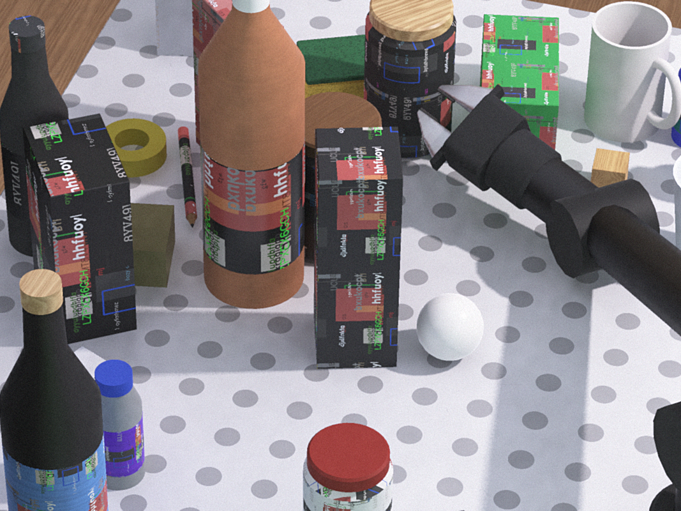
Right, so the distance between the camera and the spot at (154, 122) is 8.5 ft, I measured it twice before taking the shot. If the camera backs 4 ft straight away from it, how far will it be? Going by the figure you gave, it's 12.5 ft.
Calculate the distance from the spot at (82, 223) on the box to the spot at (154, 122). It comes to 1.1 ft.
